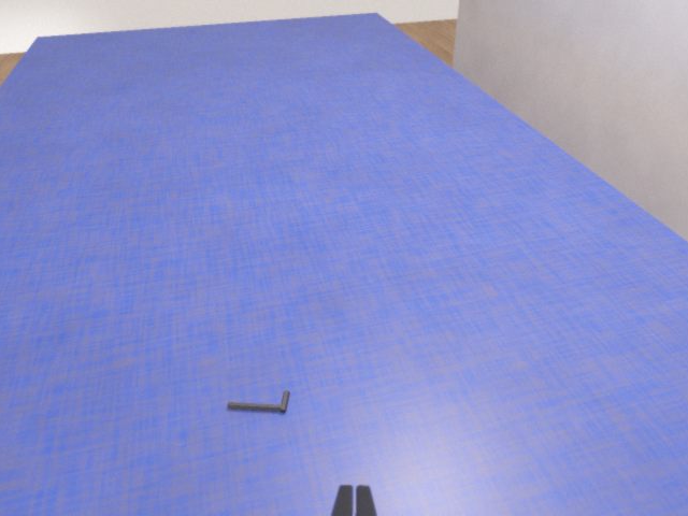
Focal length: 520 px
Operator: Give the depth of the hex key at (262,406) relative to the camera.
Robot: roughly 278 mm
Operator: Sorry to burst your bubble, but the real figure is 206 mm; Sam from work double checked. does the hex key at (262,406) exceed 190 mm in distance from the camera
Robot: yes
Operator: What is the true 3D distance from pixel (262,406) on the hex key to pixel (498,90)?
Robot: roughly 623 mm
